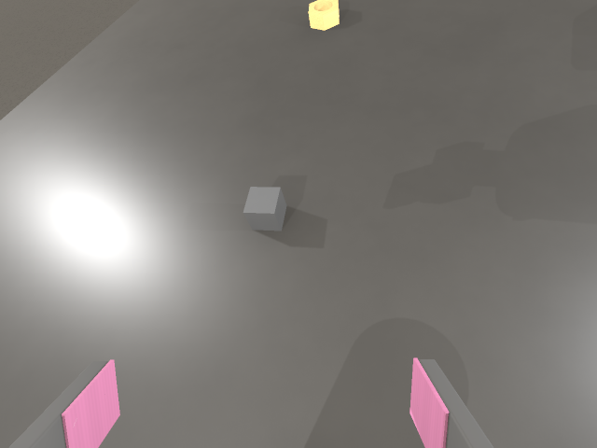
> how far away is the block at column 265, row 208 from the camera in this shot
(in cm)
29.9cm.
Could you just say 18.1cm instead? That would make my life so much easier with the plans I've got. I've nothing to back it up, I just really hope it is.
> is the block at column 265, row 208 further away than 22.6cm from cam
Yes.
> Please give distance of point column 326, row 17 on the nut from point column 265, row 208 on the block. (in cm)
30.9cm.
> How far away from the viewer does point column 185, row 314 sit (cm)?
29cm.
